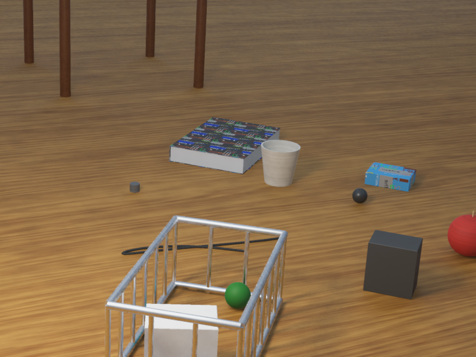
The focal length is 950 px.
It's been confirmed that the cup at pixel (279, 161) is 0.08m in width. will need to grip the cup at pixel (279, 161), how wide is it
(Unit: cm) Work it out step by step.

Physical size: about 8.0 cm (from the question)
Answer: 8.0 cm
